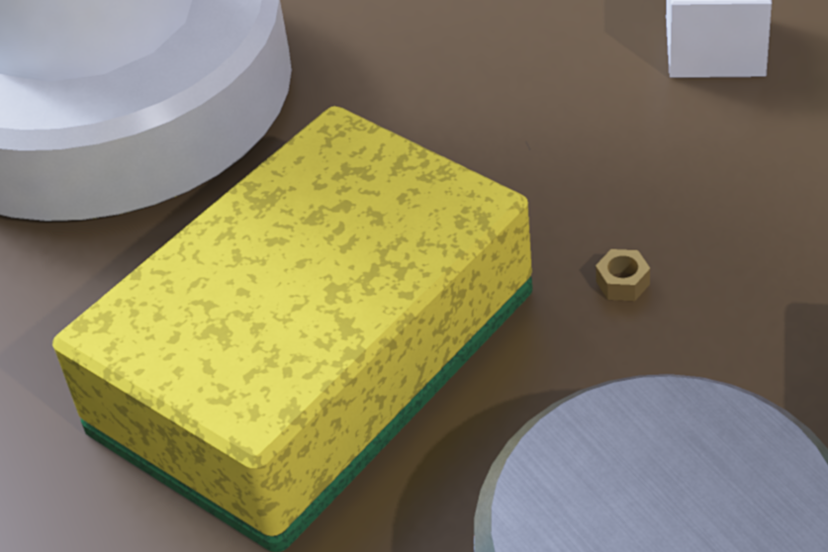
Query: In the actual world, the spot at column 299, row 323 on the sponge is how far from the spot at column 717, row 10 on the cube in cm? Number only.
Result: 17.1
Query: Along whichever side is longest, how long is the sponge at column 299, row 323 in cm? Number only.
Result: 11
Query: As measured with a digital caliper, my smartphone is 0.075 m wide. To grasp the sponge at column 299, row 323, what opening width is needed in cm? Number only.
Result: 7.5
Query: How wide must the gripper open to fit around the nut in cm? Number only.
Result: 1.4
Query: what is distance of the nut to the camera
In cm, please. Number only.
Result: 46.8
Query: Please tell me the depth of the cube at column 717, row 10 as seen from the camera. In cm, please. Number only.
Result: 51
